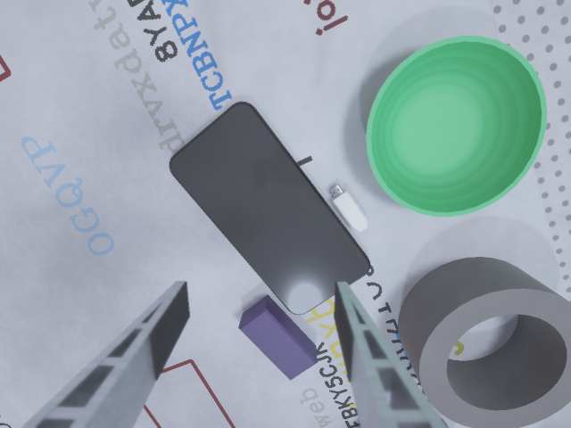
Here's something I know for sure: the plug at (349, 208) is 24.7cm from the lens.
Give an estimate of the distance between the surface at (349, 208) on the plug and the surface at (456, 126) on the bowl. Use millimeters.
about 96 mm
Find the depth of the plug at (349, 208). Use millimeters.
247 mm
